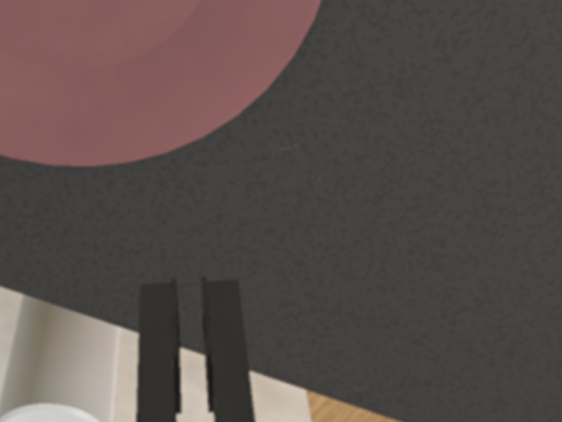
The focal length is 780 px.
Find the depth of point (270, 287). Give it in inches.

Approximately 20.7 in.

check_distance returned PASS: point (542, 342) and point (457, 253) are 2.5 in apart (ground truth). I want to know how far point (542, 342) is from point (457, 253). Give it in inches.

It comes to 2.5 in.

